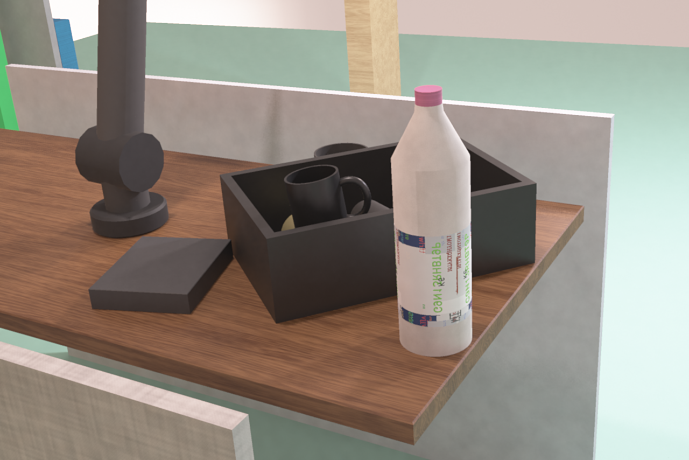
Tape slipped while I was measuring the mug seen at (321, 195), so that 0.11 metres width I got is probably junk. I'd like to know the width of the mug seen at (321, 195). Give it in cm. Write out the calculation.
Distance ≈ 118.9 cm
Edge pixels: (288, 200), (365, 184)
Apparent span = sqrt((365 - 288)^2 + (200 - 184)^2) = 79 px
Focal length ≈ 910 px
Actual span = distance * apparent span / focal length = 118.9 * 79 / 910 = 10.3 cm
